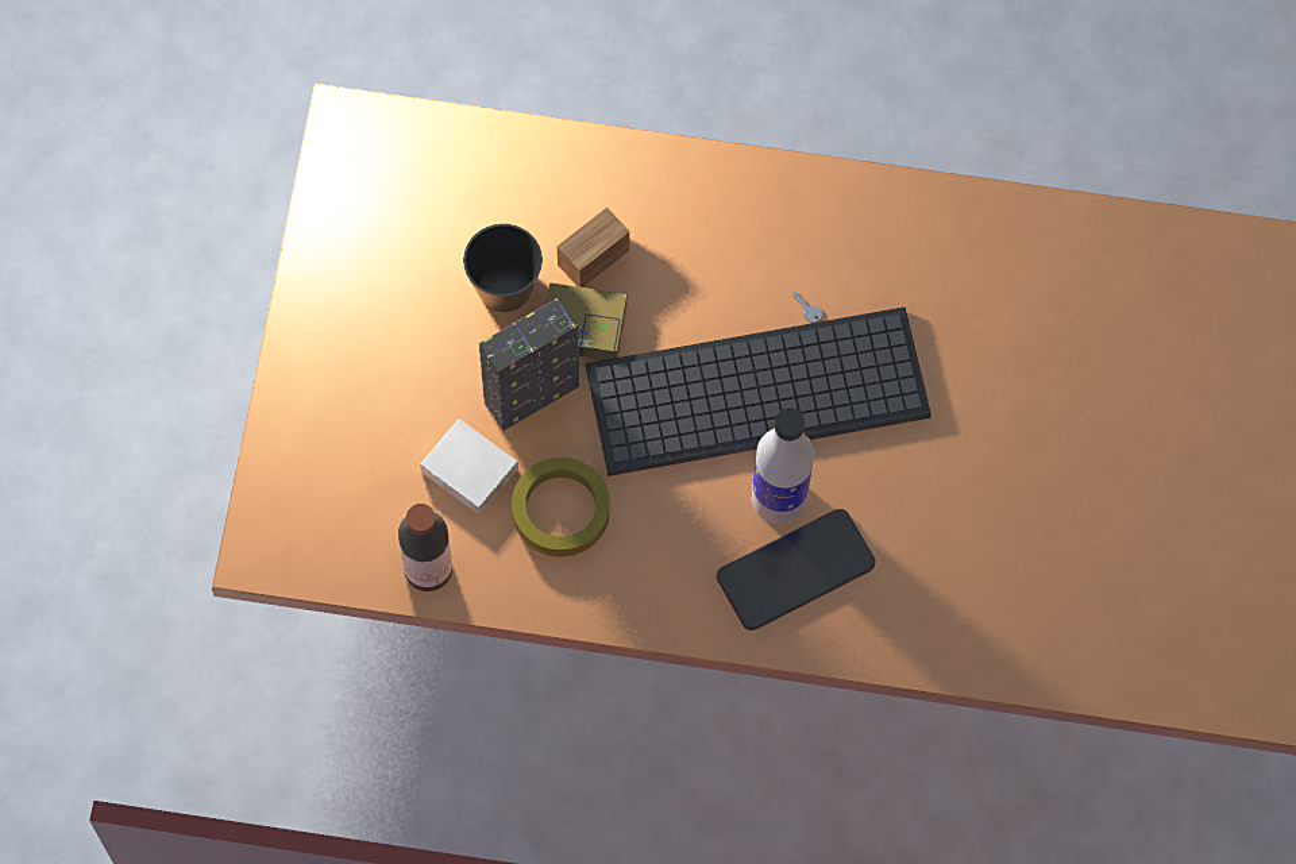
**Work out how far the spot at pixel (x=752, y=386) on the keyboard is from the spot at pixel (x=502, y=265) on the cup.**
Taking depth into account, the spot at pixel (x=752, y=386) on the keyboard and the spot at pixel (x=502, y=265) on the cup are 0.31 meters apart.

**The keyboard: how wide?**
For the keyboard, the width is 0.11 meters.

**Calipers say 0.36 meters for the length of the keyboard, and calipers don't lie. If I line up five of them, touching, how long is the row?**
That would be 1.8 meters.

